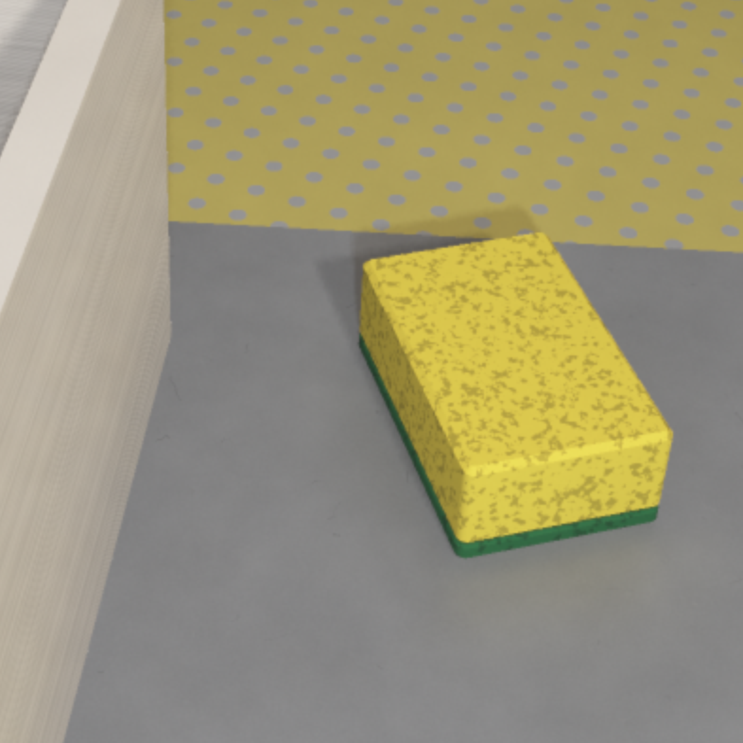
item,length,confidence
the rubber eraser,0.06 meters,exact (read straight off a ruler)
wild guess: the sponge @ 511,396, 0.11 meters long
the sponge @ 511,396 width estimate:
0.07 meters
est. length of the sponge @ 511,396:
0.1 meters
